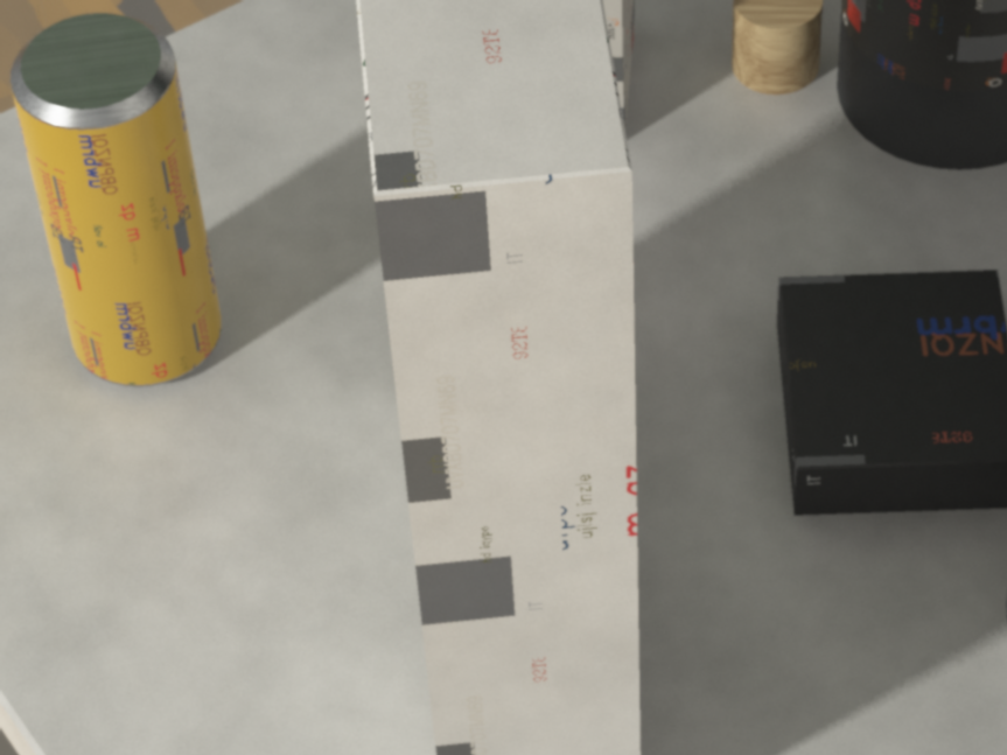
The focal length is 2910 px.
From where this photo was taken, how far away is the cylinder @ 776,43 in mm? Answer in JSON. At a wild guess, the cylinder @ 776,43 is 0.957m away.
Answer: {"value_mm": 1086}
